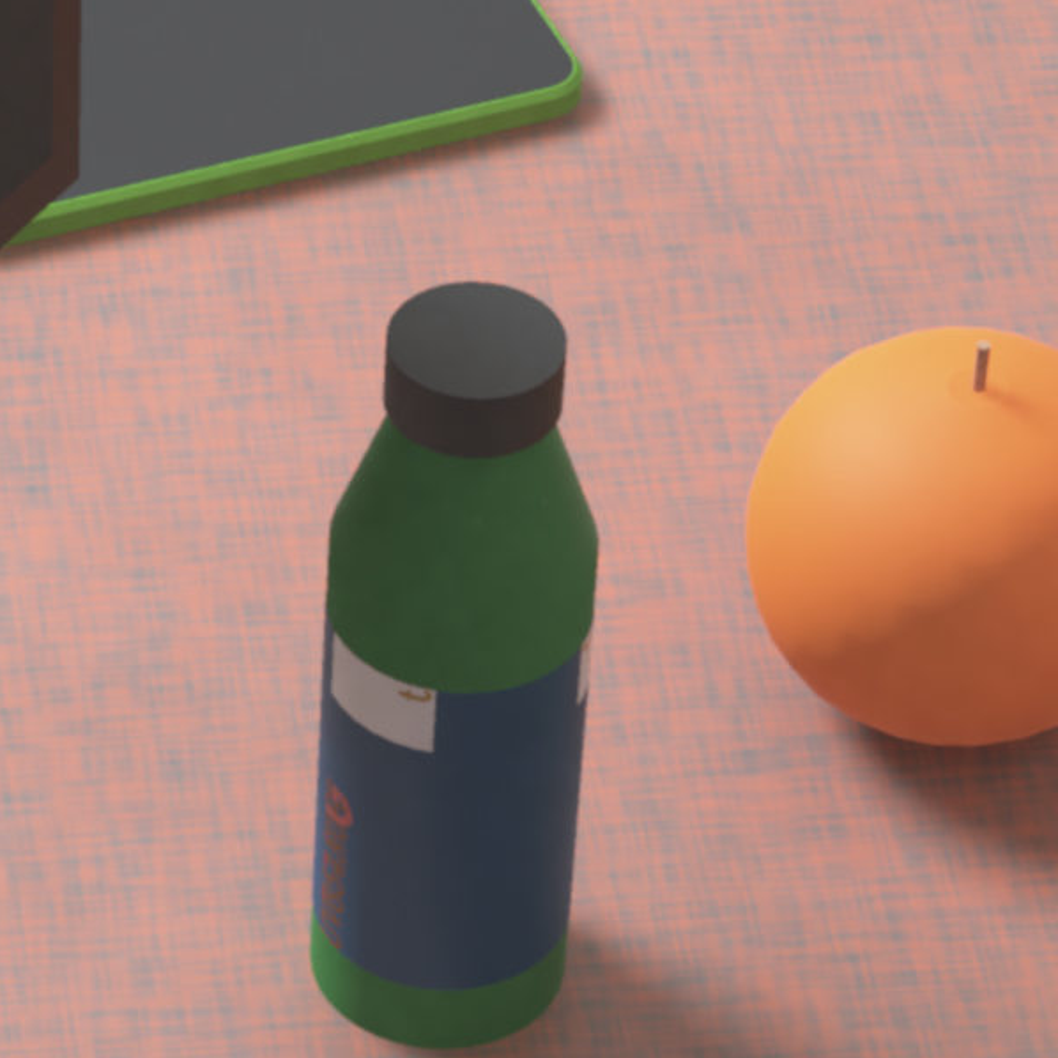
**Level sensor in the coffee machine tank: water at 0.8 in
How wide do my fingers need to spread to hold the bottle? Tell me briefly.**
1.8 in, roughly.

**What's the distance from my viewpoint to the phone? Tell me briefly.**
The depth is 56.3 in.

